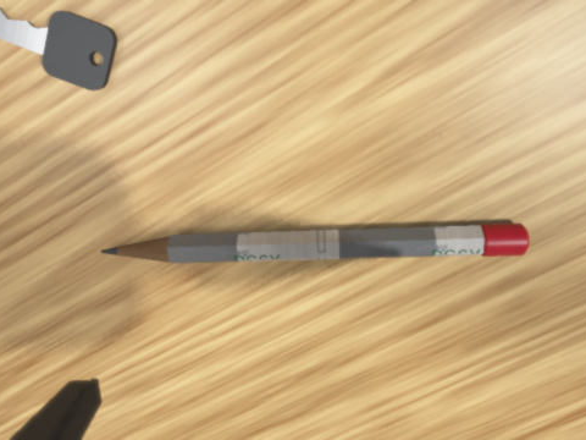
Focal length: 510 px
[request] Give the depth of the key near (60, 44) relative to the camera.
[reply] 0.144 m
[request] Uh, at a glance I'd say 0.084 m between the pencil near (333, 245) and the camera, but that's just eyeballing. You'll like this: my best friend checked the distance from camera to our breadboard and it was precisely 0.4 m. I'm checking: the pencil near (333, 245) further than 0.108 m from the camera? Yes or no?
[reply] yes
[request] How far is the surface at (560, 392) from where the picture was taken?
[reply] 0.18 m
